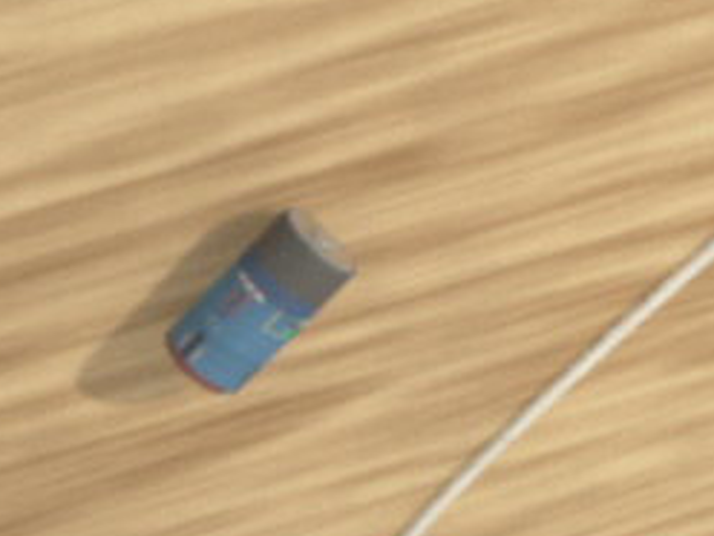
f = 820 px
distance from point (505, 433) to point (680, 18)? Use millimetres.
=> around 146 mm
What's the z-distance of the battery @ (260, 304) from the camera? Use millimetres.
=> around 219 mm
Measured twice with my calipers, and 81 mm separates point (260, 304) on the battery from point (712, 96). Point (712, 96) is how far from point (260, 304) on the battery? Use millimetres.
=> 81 mm
